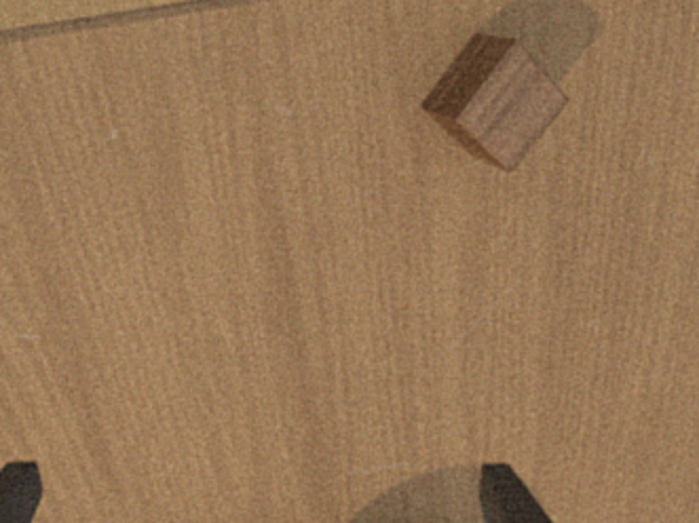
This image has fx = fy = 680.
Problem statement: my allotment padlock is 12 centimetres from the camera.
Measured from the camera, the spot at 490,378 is 29 centimetres away.
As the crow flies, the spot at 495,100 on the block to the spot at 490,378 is 12 centimetres.
